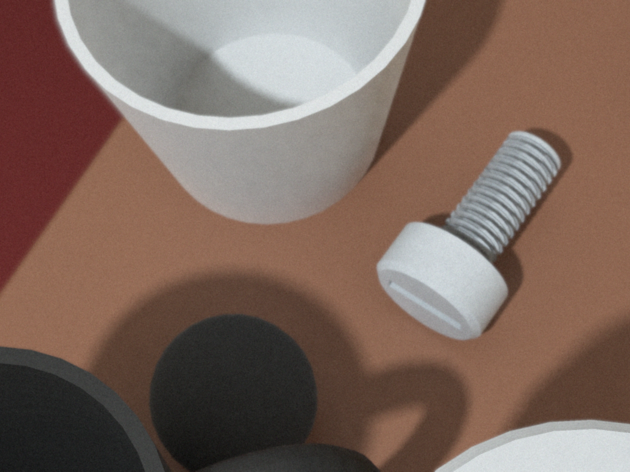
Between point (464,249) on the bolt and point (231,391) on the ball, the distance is 6.6cm.
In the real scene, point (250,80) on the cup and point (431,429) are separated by 10.9cm, point to point.
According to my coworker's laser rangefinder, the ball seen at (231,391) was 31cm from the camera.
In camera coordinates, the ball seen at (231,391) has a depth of 31cm.
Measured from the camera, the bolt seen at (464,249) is 33.1cm away.
